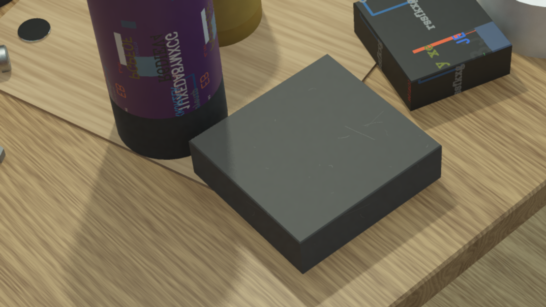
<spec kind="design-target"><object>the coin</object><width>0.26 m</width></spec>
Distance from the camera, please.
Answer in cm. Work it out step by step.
Real size ~ 2.4 cm
Endpoints: (17, 30), (50, 30)
Size in pixels = 50 - 17 = 33 px
Focal length ~ 1400 px
Distance from the camera = focal length * real size / size in pixels = 1400 * 2.4 / 33 = 101.8 cm
